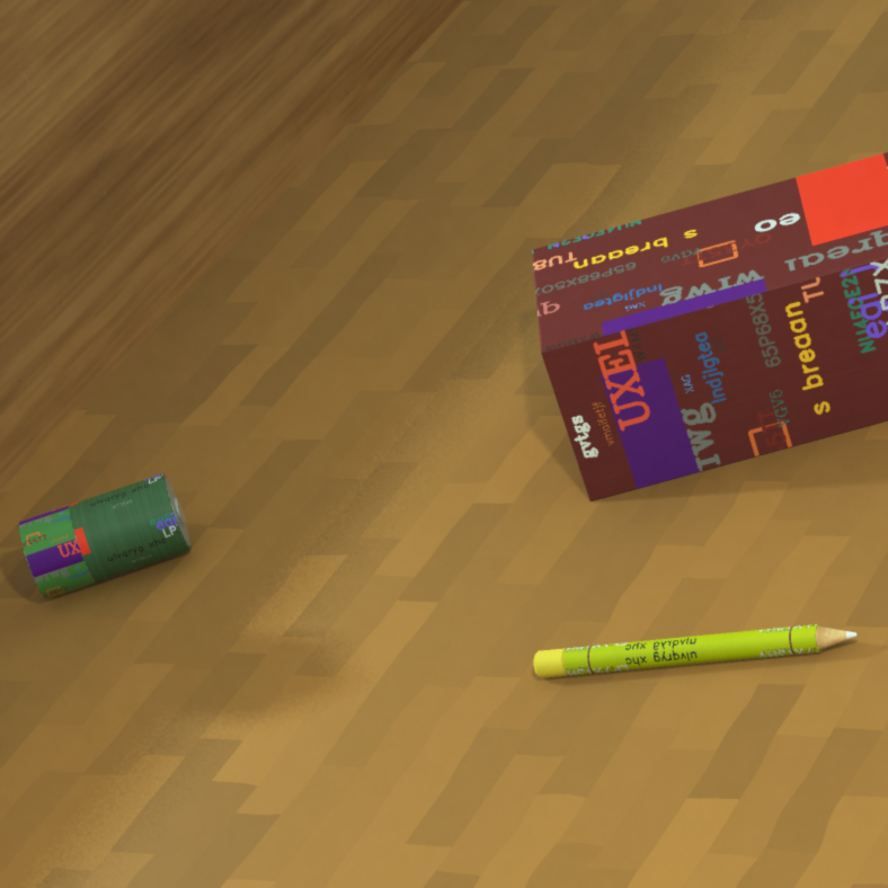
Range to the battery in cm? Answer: 141 centimeters.
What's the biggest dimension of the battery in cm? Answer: 6 centimeters.
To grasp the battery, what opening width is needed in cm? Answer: 3 centimeters.
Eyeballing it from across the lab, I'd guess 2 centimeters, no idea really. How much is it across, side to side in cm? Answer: 3 centimeters.
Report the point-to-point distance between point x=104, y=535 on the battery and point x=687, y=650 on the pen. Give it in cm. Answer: 28 centimeters.
